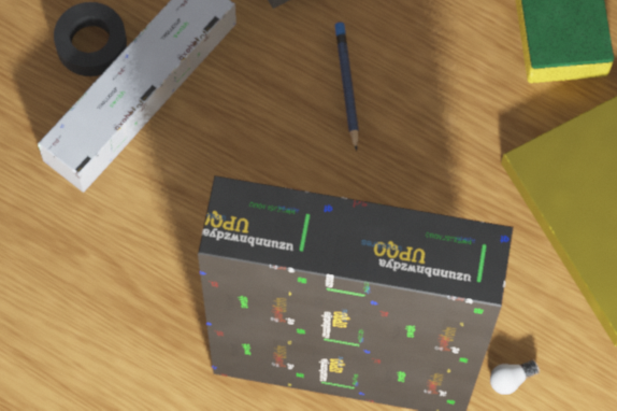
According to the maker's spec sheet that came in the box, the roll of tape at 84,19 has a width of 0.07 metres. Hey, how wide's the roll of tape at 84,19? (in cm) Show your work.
Actual size = 7.0 cm (from the question)
Answer: 7.0 cm
